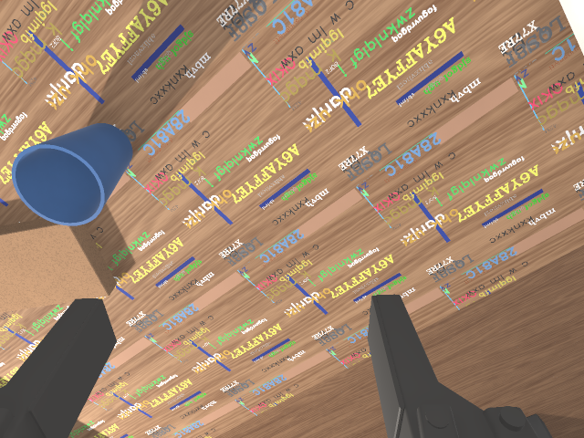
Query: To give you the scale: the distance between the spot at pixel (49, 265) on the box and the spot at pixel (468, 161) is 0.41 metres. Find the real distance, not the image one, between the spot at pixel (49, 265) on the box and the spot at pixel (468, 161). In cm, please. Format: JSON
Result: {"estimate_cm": 41}
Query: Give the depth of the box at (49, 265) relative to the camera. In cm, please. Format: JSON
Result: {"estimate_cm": 38.9}
